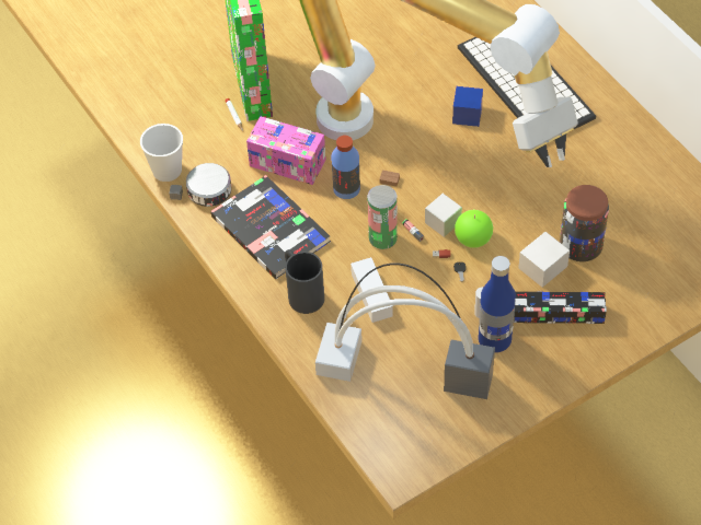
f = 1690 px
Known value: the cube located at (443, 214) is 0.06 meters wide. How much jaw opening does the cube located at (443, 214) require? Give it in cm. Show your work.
Physical size = 6.0 cm (your figure)
No estimate is needed, so the answer is 6.0 cm.
